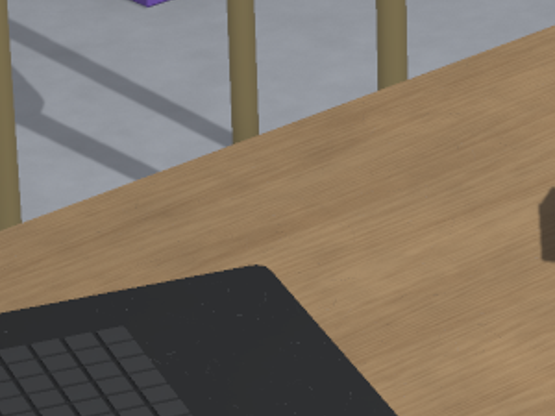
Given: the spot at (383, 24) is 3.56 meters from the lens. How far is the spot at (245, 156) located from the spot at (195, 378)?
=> 0.32 meters
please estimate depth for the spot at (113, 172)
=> 3.97 meters
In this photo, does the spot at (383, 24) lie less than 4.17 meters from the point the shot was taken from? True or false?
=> True
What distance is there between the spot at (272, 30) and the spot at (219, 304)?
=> 2.13 meters
